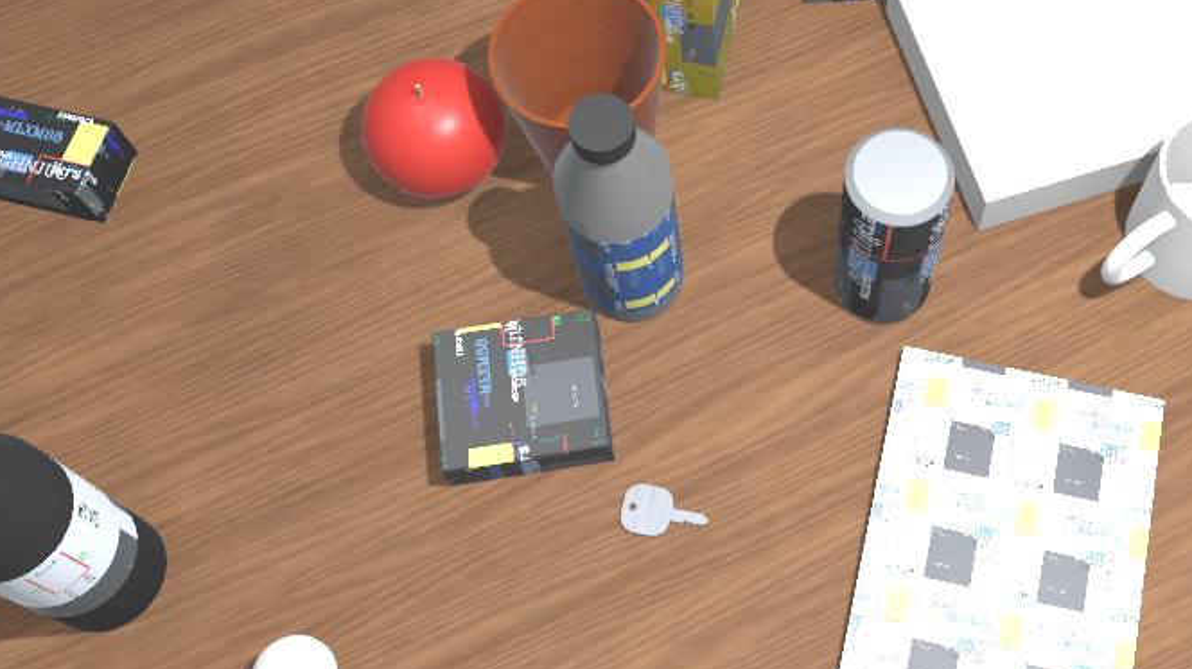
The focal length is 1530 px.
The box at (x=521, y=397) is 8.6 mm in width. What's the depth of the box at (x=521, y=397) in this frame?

78.9 cm

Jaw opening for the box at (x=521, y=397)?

About 8.6 cm, going by the photo. Is 8.6 mm a typo?

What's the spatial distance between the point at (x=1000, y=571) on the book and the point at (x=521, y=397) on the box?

25.9 cm

